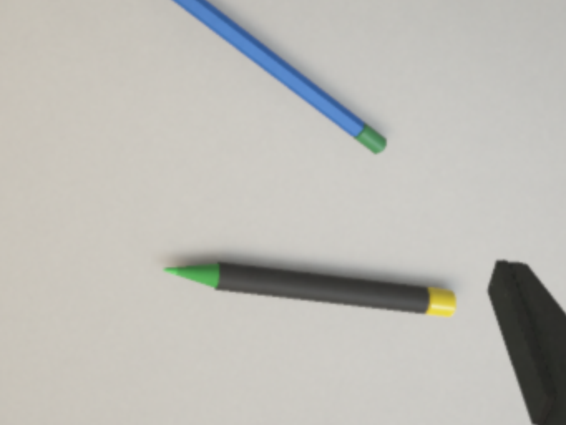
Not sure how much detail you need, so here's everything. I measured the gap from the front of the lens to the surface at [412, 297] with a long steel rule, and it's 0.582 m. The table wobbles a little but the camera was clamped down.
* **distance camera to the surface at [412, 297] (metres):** 0.582
